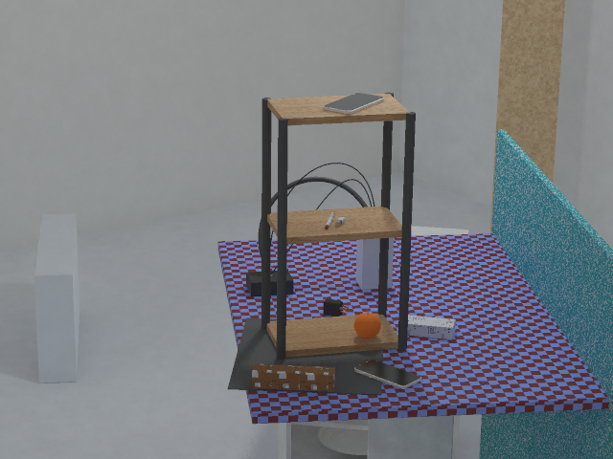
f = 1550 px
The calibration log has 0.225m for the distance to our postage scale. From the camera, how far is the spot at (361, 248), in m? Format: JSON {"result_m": 4}
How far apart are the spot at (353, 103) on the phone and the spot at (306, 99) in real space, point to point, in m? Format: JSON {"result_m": 0.12}
